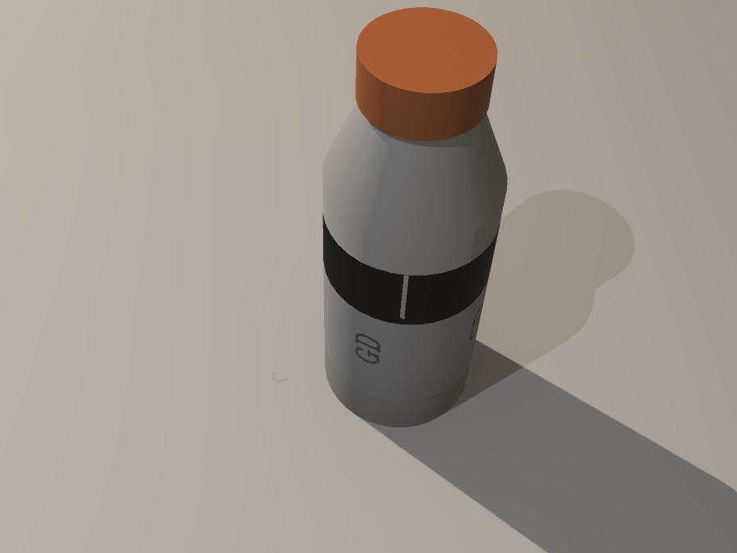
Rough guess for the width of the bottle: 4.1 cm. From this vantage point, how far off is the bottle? The bottle sits about 19.4 cm away.
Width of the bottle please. Something like 4.2 cm.
